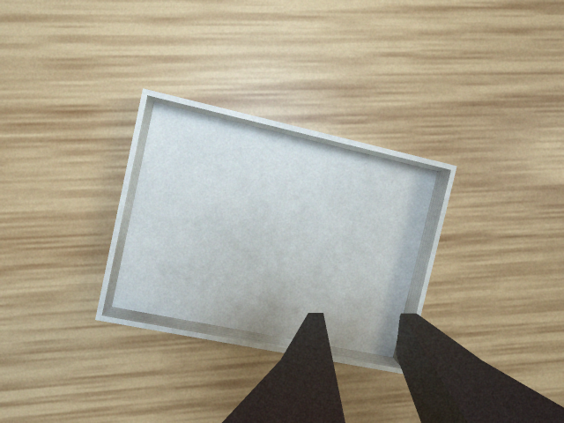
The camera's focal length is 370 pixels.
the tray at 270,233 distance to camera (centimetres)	22.4
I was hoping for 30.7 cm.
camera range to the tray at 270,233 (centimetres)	22.4
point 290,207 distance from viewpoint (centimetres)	22.4
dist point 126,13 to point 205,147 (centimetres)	8.8
